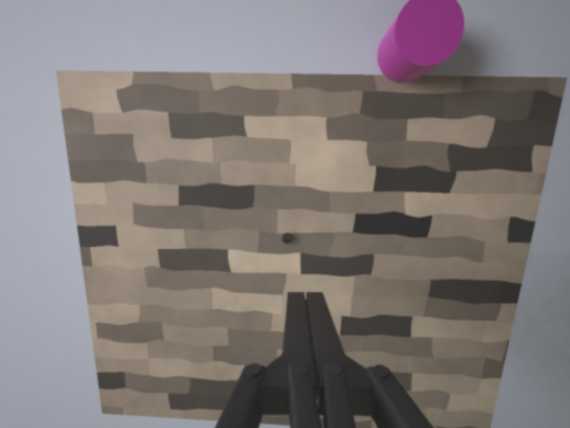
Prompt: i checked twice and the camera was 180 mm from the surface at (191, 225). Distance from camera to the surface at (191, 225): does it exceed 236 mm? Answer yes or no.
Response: No.

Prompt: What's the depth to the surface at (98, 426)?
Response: 218 mm.

